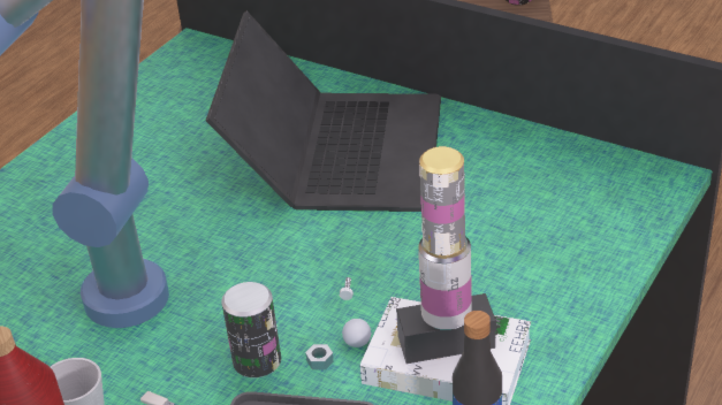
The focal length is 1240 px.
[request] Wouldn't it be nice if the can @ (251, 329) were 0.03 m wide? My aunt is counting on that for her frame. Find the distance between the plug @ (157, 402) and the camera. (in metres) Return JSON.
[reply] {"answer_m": 1.63}
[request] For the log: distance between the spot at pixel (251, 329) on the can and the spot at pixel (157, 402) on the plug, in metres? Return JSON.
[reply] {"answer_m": 0.16}
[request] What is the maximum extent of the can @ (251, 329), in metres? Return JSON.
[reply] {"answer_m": 0.13}
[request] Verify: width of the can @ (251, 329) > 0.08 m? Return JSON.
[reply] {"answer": false}
